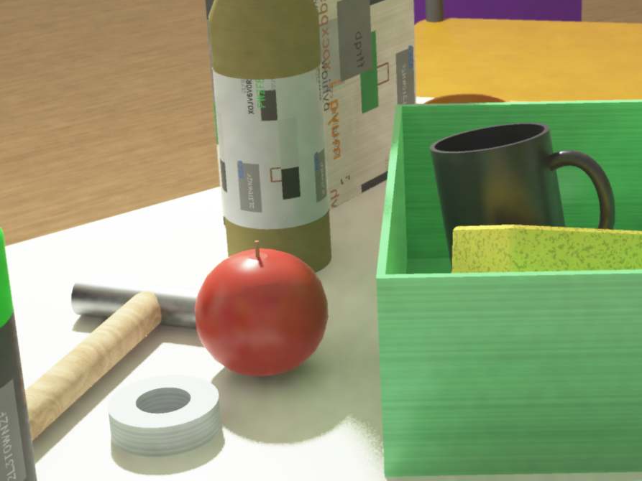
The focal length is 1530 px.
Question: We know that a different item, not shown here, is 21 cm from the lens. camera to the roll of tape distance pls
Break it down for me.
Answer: Physical span ≈ 6.2 cm
Endpoints: (109, 421), (219, 409)
Span in pixels = √((219 - 109)² + (421 - 409)²) = 111 px
Distance = focal length × physical span / span in pixels = 1530 × 6.2 / 111 = 85.5 cm
